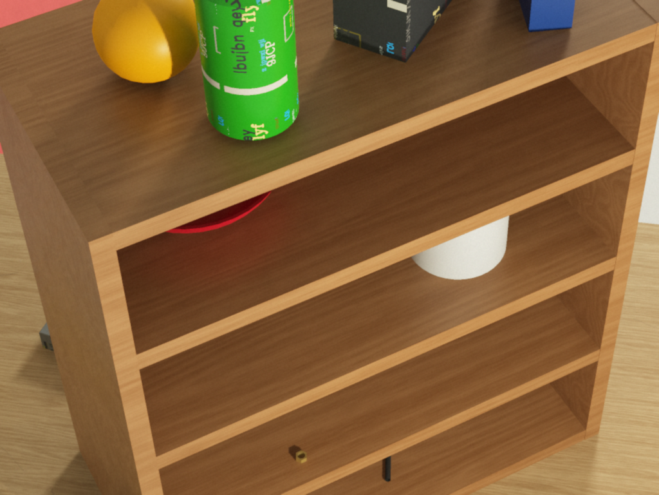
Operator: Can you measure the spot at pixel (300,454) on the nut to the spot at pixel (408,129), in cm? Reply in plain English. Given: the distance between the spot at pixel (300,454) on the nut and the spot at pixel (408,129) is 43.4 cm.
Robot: I get 43.4 cm.
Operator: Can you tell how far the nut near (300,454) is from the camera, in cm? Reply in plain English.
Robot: The depth is 149.7 cm.
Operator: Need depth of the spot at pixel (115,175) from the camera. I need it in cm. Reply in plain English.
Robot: 115.1 cm from the camera.
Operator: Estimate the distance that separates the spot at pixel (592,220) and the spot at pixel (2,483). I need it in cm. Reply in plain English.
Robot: Straight line: 70.8 cm.
